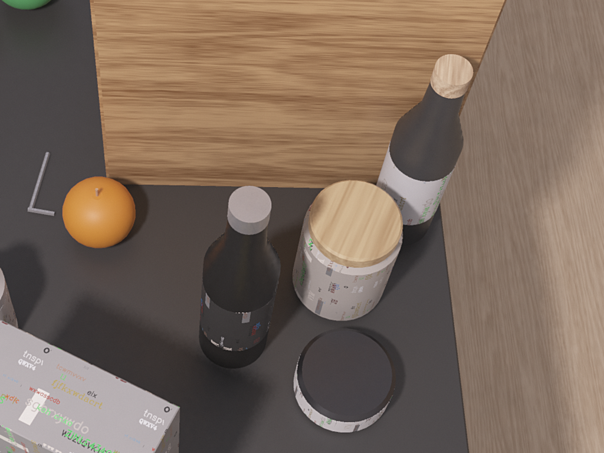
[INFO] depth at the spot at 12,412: 68.6 centimetres.
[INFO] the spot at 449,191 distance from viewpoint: 183.6 centimetres.
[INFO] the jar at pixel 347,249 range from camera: 87.1 centimetres.
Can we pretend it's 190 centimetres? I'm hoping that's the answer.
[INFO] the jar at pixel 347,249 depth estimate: 87.1 centimetres.
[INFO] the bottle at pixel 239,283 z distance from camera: 80.3 centimetres.
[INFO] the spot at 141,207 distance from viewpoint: 100.3 centimetres.
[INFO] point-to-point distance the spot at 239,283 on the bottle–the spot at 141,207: 23.4 centimetres.
